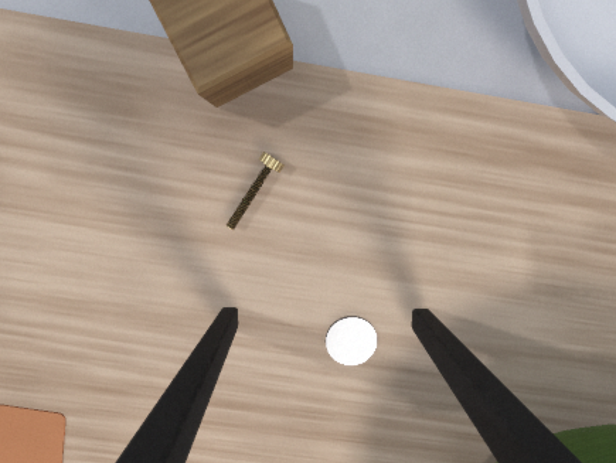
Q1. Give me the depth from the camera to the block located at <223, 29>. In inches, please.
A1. Around 4.5 in

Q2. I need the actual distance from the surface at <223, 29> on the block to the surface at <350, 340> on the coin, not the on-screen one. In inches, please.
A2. Around 5 in

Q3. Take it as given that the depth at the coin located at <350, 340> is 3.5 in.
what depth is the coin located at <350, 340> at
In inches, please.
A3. 3.5 in

